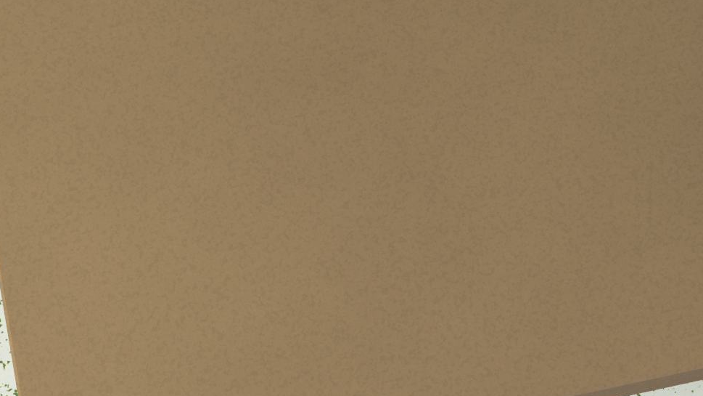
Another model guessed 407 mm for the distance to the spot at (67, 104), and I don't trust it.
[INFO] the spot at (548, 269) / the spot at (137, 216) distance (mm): 87
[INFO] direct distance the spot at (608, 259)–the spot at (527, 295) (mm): 19
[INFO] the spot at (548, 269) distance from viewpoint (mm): 368
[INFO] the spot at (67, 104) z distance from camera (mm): 378
